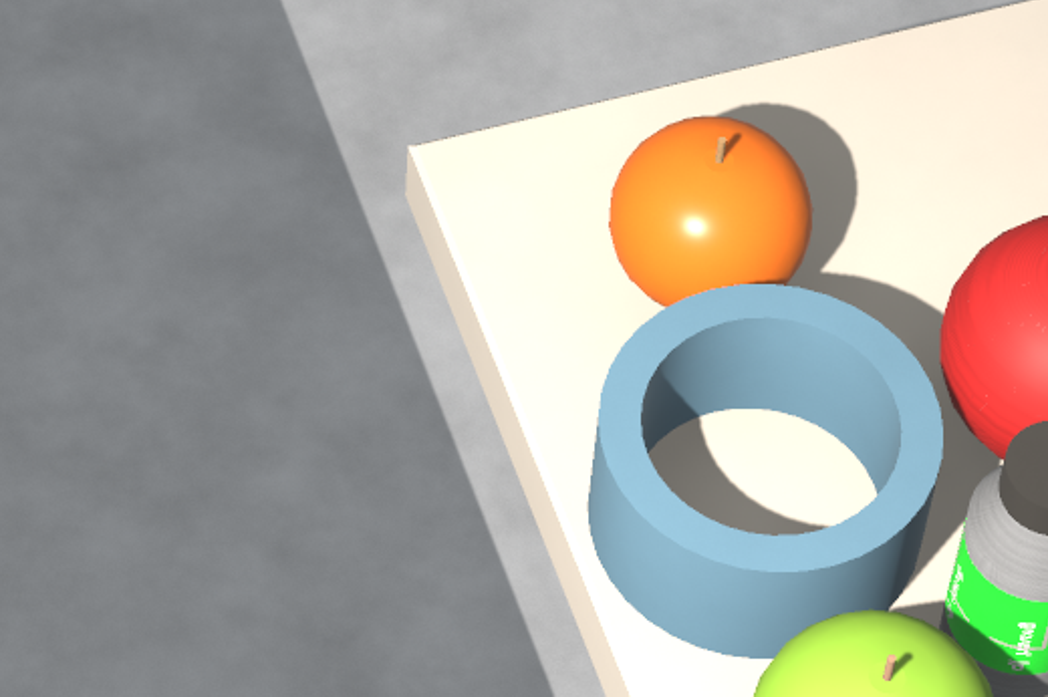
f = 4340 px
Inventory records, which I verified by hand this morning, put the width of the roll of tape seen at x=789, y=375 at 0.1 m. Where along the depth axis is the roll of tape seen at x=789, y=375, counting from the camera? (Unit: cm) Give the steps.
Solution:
Actual size ≈ 10.0 cm (your figure)
Edges: (596, 450), (931, 492)
Size in the image = √((931 − 596)² + (492 − 450)²) = 338 px
Depth = focal length × actual size / size in the image = 4340 × 10.0 / 338 = 128.4 cm
